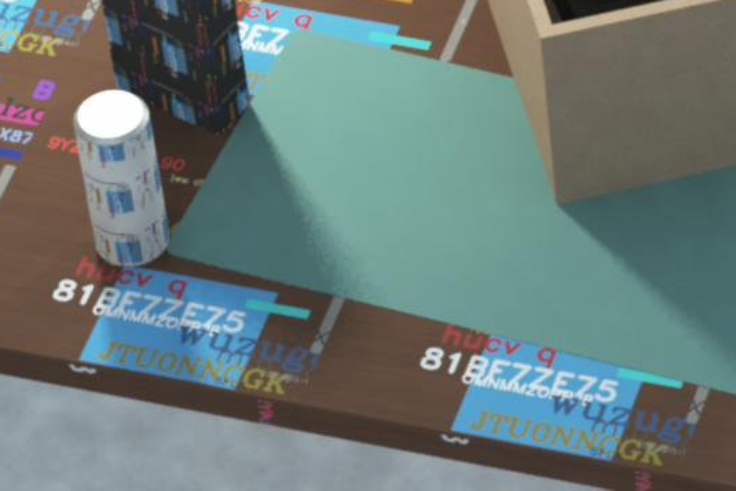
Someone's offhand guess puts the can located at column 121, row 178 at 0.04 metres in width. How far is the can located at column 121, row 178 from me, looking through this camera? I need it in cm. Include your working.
True size ≈ 5.3 cm
Opposite edges: (84, 185), (158, 172)
Apparent size = sqrt((158 - 84)^2 + (185 - 172)^2) = 75 px
Focal length ≈ 5560 px
Depth = focal length * true size / apparent size = 5560 * 5.3 / 75 = 392.9 cm
